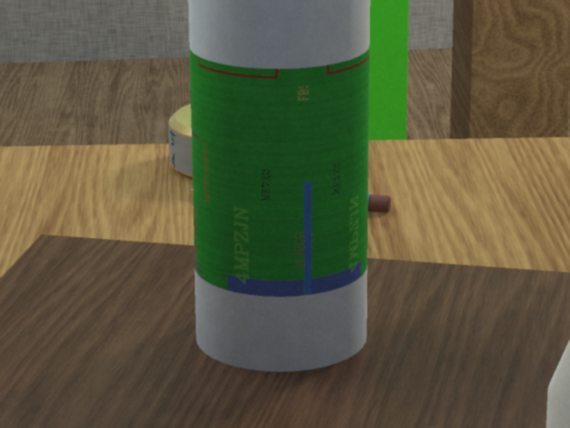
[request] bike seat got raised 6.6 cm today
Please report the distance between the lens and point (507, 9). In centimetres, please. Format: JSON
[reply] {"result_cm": 242.8}
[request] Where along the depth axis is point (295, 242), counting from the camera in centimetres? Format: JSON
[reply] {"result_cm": 92.4}
